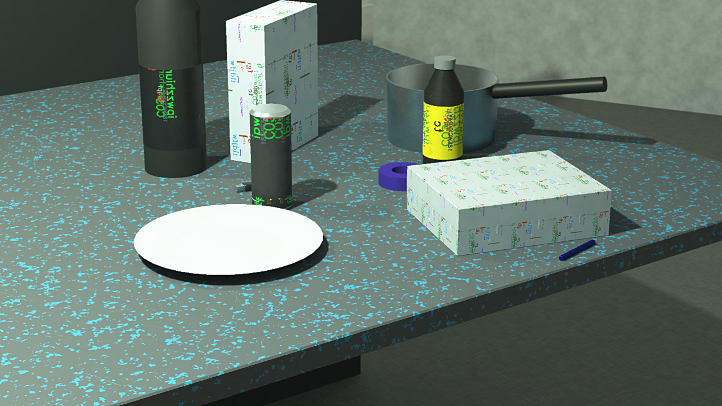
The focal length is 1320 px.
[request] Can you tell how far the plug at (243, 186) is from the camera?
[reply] 1.79 m
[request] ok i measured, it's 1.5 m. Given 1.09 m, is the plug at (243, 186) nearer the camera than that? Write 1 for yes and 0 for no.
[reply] 0
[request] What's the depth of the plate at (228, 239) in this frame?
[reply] 1.36 m
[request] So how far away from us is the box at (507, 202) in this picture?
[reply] 1.33 m
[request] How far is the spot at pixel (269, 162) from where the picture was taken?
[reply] 1.42 m
